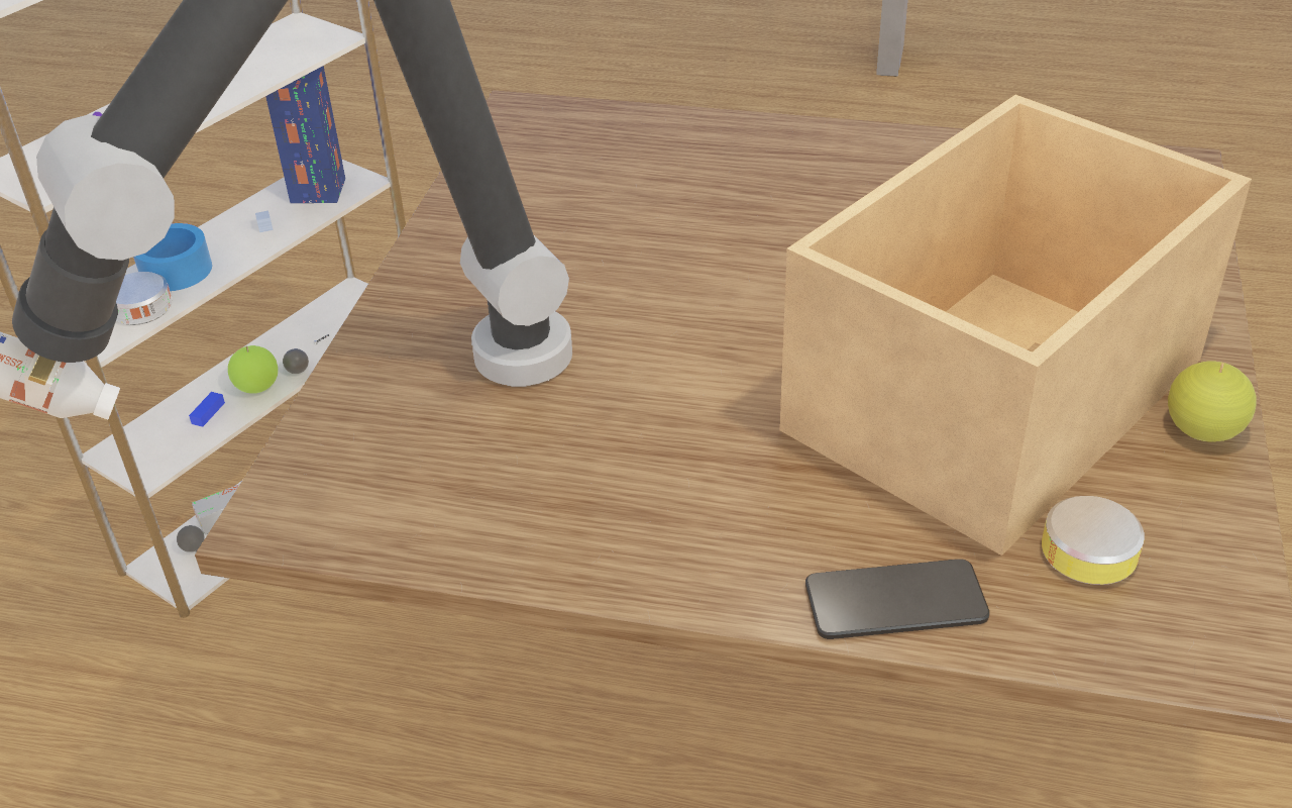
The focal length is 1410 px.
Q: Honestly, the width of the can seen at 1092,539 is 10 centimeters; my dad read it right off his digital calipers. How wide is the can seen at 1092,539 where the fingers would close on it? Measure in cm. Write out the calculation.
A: Actual size ≈ 10.0 cm (given)
There's nothing to calculate: the width is 10.0 cm.
